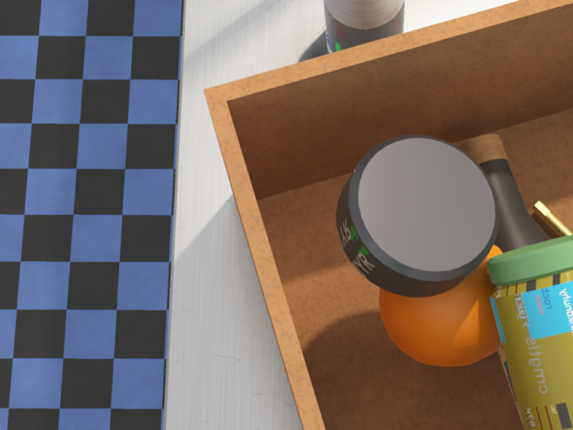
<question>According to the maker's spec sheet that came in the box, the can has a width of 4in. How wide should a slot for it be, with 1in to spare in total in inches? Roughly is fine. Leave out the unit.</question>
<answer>5</answer>
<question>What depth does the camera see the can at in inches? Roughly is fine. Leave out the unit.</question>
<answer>36</answer>
